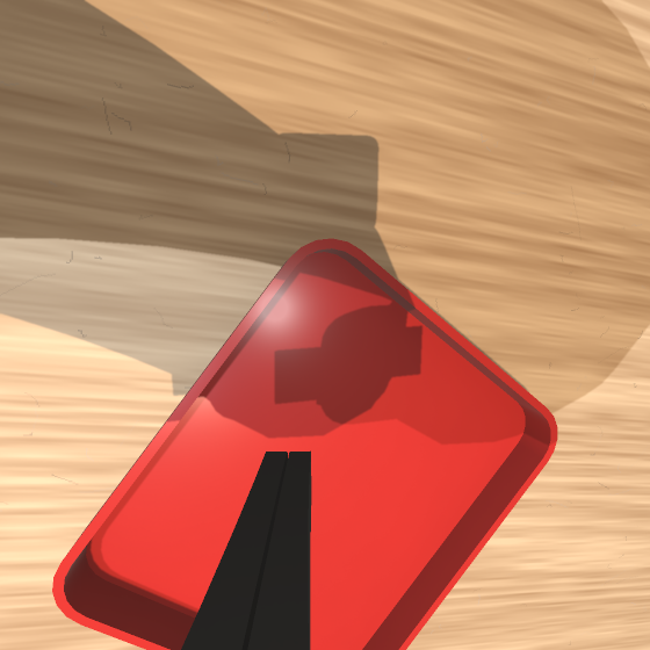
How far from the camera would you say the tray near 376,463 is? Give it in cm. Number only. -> 14.4
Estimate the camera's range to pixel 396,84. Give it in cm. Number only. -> 12.5
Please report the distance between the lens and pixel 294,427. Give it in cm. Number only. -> 13.4
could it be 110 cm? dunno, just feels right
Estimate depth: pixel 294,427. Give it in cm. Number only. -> 13.4
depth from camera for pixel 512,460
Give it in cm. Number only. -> 15.4
